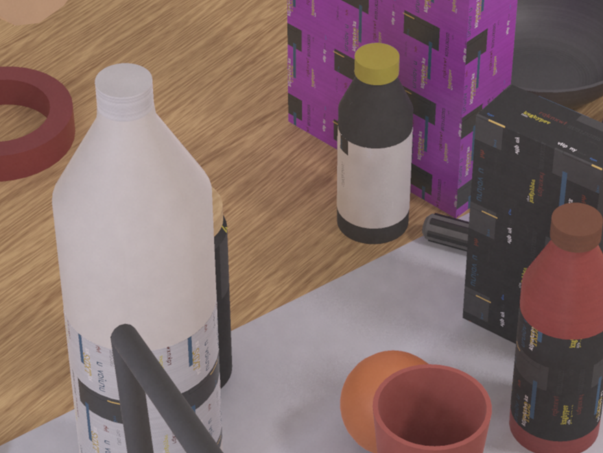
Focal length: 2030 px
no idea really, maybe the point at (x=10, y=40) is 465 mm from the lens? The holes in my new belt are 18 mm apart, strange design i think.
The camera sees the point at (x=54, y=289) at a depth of 1405 mm.
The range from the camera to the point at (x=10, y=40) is 1626 mm.
